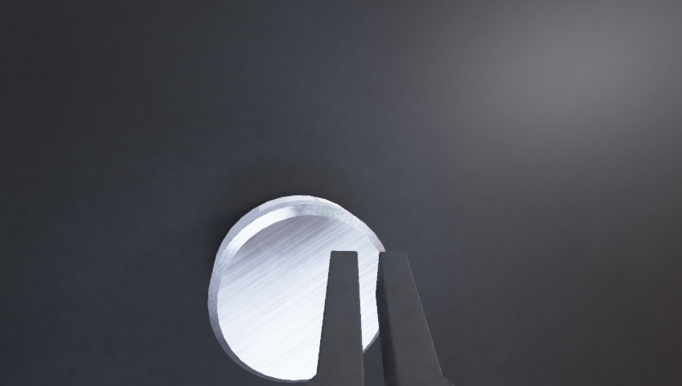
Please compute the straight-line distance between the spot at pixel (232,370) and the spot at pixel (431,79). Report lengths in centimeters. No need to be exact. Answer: 19
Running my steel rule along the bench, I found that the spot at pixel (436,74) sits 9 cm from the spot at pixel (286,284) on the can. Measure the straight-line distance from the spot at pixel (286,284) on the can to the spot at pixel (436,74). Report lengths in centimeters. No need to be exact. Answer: 9
